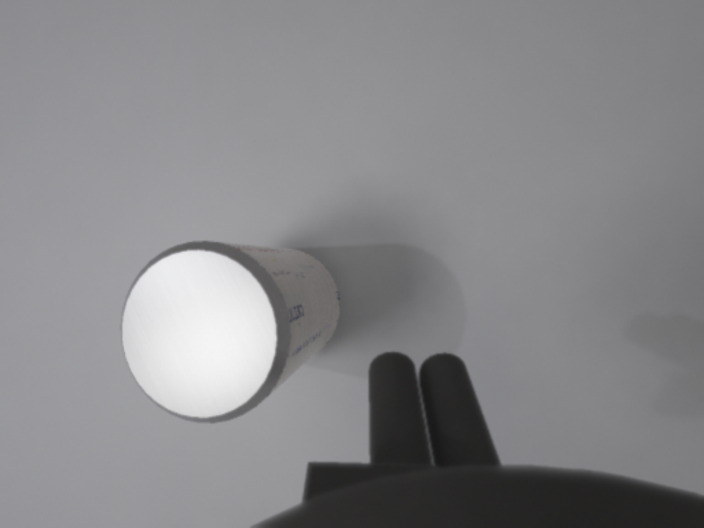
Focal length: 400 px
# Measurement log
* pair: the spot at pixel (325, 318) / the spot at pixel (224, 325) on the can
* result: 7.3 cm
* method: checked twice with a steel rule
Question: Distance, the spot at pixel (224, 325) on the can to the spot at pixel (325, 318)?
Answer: 7.3 cm

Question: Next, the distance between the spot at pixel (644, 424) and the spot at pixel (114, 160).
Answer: 40.2 cm

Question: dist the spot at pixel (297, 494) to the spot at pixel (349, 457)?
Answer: 4.7 cm

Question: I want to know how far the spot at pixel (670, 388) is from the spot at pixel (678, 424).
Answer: 2.2 cm

